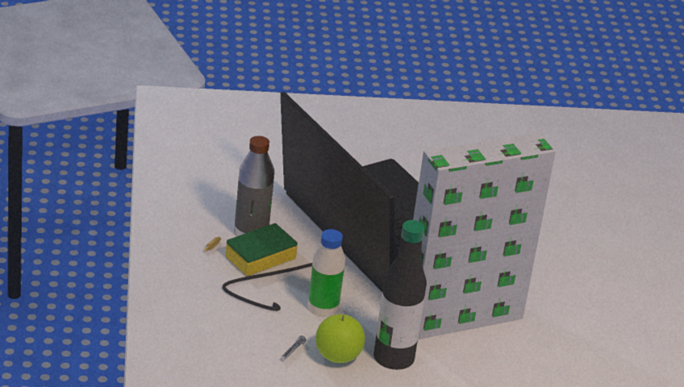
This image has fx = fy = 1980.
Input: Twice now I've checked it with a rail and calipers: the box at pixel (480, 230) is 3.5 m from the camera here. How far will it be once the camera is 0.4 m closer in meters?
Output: 3.1 m
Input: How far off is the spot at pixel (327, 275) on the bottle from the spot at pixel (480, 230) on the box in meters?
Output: 0.29 m
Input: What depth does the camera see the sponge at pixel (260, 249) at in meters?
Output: 3.71 m
